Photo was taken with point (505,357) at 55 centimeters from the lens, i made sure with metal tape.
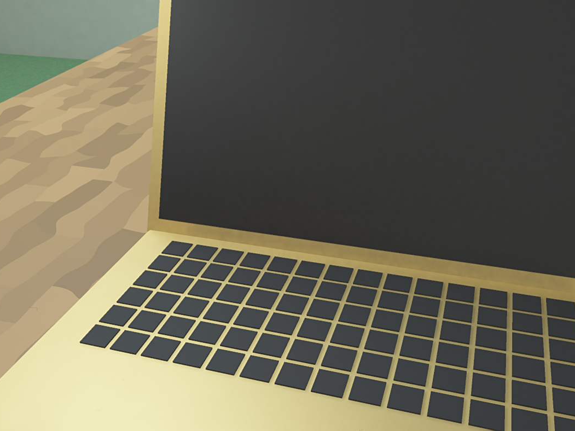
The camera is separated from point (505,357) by 55 centimeters.
